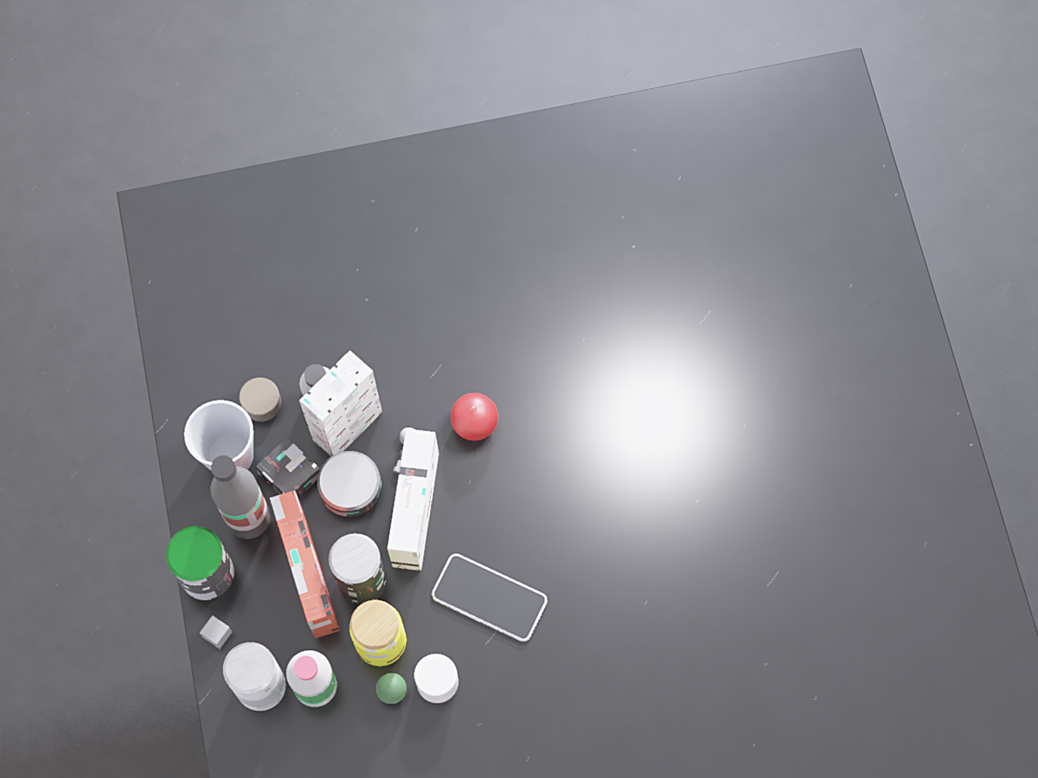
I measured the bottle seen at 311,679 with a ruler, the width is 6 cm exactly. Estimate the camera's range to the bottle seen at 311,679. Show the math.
Actual size = 6.0 cm (given)
Edge pixels: (292, 688), (331, 669)
Size in the image = √((331 − 292)² + (688 − 669)²) = 43 px
Focal length ≈ 2040 px
Depth = focal length × actual size / size in the image = 2040 × 6.0 / 43 = 284.7 cm
